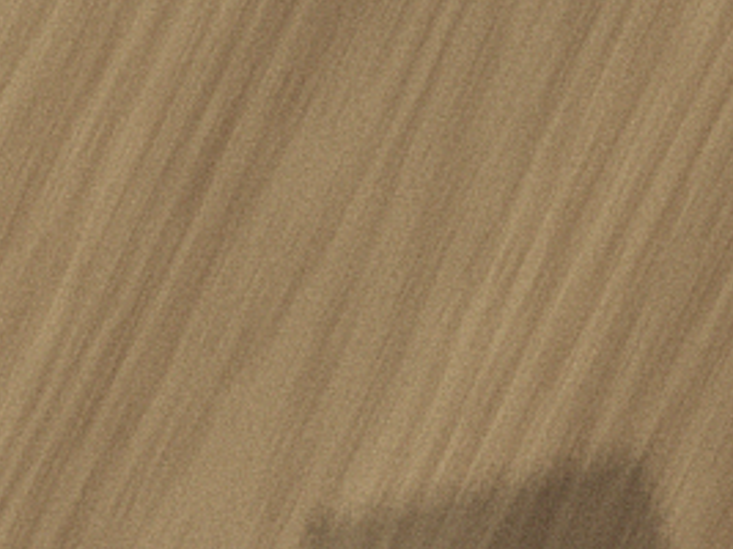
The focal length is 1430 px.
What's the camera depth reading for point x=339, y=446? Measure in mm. 343 mm
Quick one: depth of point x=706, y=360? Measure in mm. 338 mm
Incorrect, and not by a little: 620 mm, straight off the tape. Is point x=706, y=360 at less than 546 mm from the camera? No
